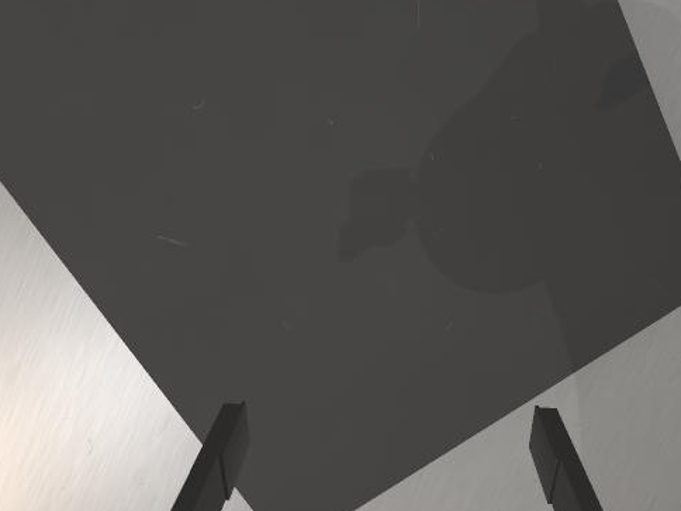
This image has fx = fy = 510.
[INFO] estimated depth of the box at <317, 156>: 181 millimetres
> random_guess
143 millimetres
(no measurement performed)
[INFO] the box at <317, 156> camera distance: 181 millimetres
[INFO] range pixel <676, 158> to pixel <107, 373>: 246 millimetres
